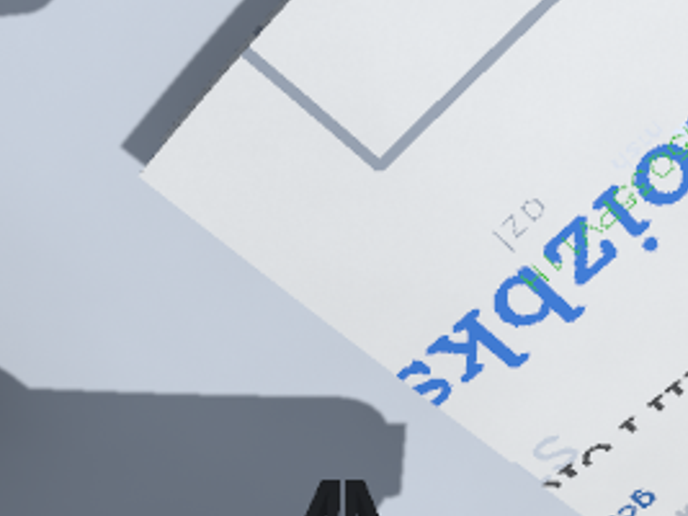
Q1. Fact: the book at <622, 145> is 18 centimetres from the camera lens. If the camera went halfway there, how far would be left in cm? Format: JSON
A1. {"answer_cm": 9}

